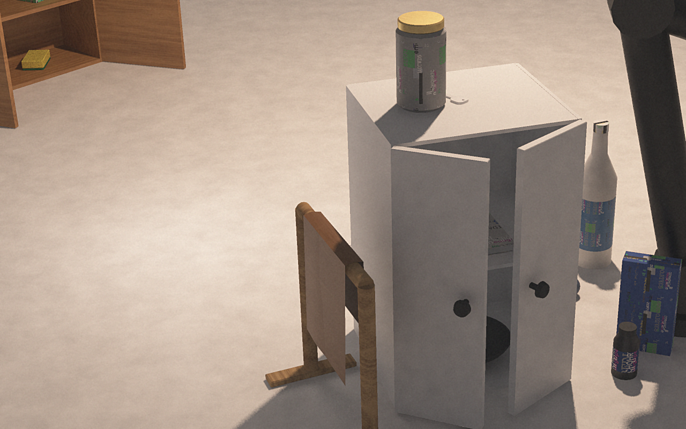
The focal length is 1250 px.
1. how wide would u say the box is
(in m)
0.1 m
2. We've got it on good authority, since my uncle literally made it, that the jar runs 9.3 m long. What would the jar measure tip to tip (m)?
9.3 m can't be right. It looks like about 0.16 m.
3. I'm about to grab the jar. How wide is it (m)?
roughly 0.08 m
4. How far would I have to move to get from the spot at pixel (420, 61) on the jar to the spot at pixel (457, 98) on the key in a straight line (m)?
It comes to 0.12 m.
